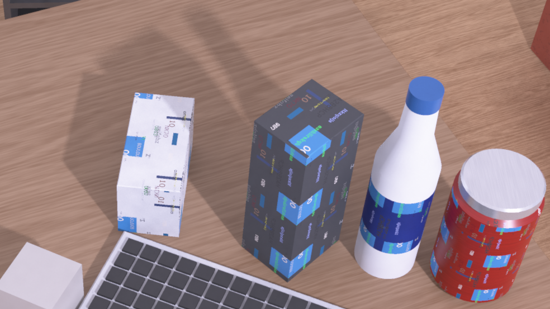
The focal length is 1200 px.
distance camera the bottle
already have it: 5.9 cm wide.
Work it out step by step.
True span = 5.9 cm (as stated)
Edges: (372, 168), (436, 186)
Span in pixels = √((436 − 372)² + (186 − 168)²) = 66 px
Depth = focal length × true span / span in pixels = 1200 × 5.9 / 66 = 107.3 cm
